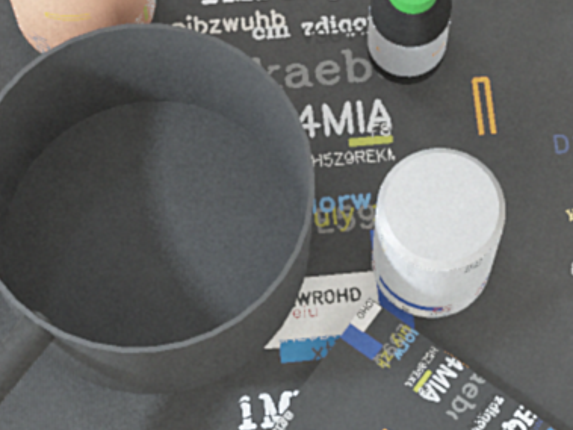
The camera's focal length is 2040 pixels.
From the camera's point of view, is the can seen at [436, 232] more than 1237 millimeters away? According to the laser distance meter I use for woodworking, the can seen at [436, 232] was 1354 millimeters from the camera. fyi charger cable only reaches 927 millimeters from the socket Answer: yes
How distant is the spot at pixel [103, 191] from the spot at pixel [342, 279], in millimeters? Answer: ~186 millimeters
